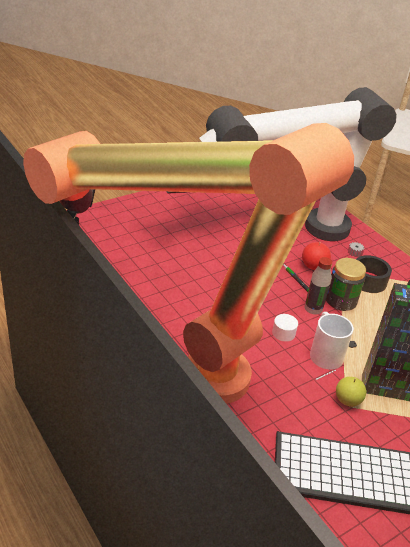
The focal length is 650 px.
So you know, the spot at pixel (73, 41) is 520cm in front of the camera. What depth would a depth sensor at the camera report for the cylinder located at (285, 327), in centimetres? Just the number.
179
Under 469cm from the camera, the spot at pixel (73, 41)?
nope
